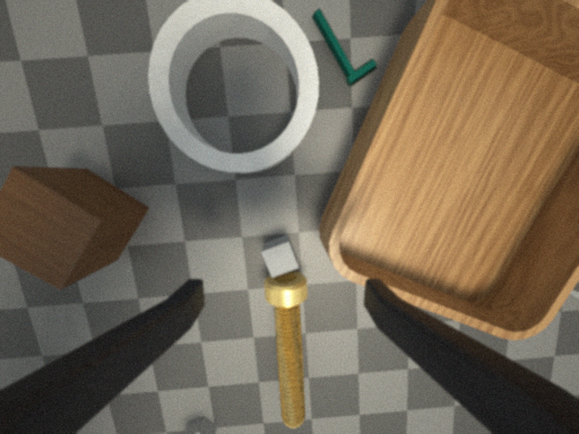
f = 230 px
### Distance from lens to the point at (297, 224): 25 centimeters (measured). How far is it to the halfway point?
12.5 centimeters.

